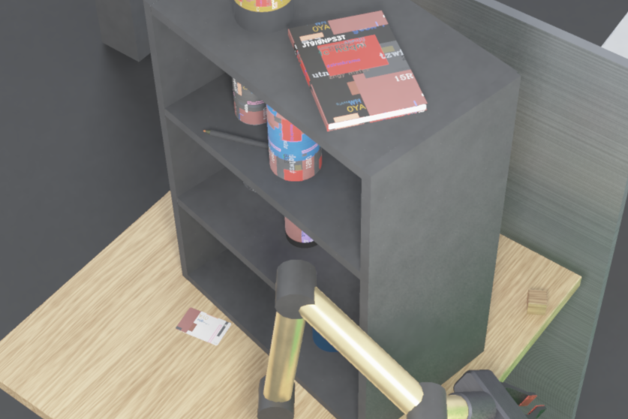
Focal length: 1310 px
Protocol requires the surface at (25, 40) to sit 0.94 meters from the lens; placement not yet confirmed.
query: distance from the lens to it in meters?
4.26 meters
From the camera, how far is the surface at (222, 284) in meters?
2.38 meters
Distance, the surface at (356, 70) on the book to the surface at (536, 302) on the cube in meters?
0.71 meters
